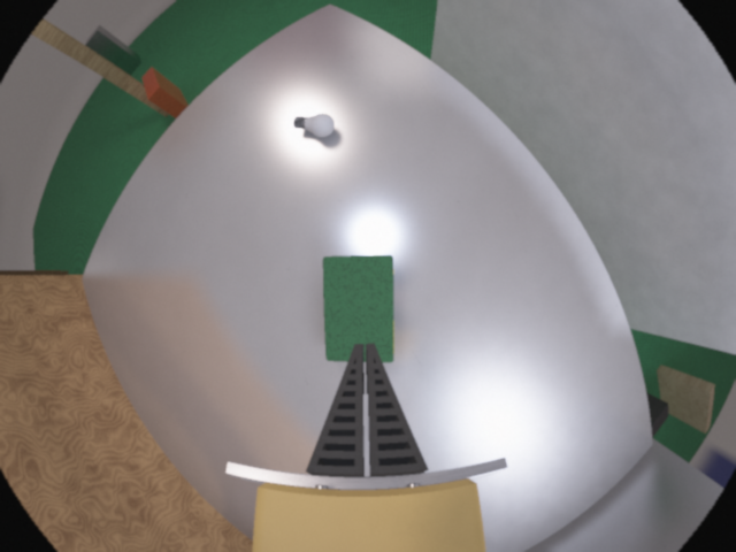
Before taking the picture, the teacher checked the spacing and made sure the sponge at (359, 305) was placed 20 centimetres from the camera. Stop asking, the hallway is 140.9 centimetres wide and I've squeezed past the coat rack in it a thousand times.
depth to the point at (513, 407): 20.4 centimetres
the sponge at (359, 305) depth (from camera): 20 centimetres
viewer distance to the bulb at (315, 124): 20.1 centimetres
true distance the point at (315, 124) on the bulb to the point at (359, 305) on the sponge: 16.3 centimetres
